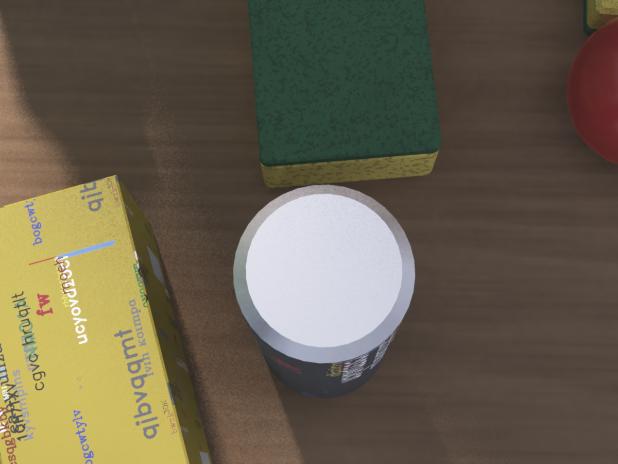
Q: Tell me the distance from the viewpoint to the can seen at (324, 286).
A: 28.3 cm
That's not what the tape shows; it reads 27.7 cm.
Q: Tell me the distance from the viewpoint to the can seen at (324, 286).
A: 27.7 cm
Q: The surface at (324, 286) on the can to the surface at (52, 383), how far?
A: 11 cm
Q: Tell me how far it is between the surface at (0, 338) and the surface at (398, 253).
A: 14.4 cm
